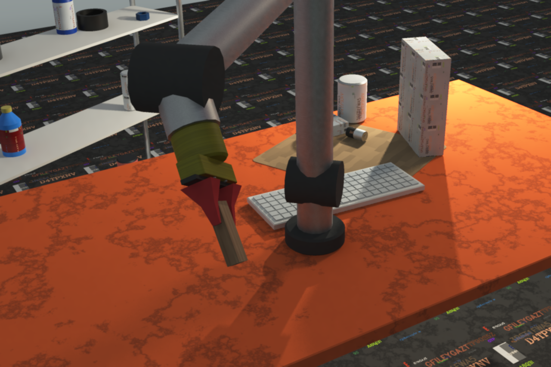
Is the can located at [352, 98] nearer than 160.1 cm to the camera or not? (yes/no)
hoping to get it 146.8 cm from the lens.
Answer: no
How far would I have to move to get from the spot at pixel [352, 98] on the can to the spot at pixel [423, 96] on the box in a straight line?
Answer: About 26 cm apart.
